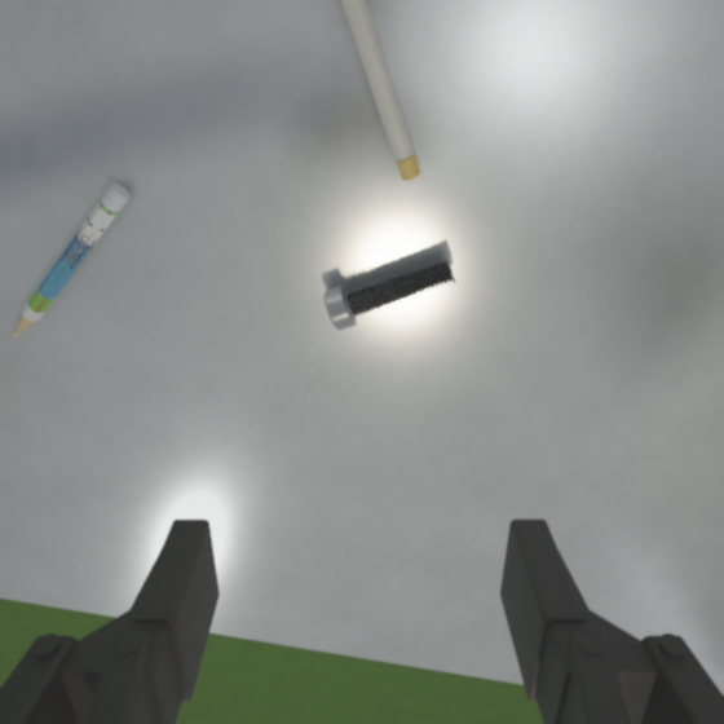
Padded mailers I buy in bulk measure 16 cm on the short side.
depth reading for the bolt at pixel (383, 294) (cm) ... 33.6
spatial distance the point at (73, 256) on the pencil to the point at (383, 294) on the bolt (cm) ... 17.5
